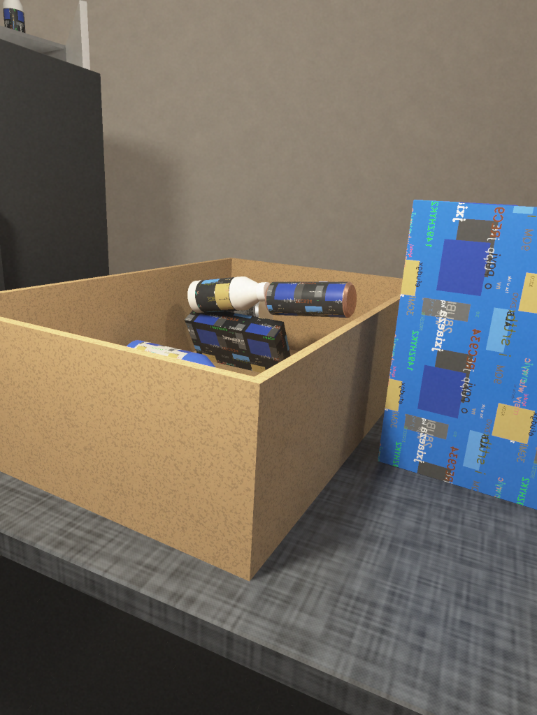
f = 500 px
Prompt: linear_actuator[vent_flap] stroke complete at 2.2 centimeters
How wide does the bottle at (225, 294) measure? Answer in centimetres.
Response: 5.2 centimeters

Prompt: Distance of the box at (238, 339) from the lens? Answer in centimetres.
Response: Somewhere near 82.8 centimeters.

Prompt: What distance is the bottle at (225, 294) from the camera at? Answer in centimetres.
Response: Its depth is about 79.5 centimeters.

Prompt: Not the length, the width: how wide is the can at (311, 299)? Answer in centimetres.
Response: Close to 5.1 centimeters.

